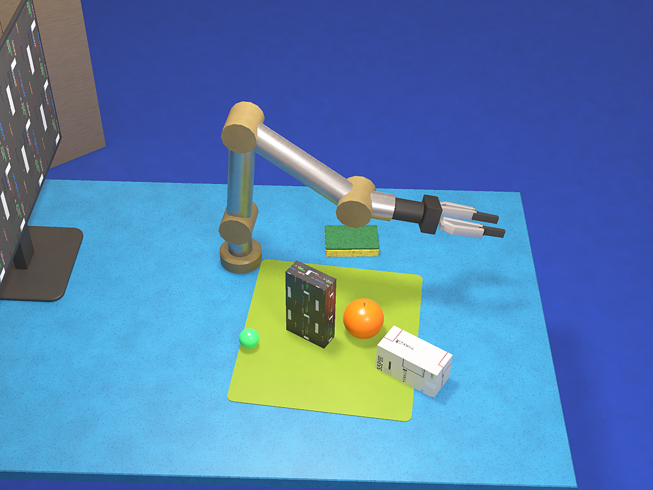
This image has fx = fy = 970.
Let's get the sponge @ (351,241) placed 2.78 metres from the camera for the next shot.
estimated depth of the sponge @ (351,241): 2.08 metres
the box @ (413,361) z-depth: 1.78 metres
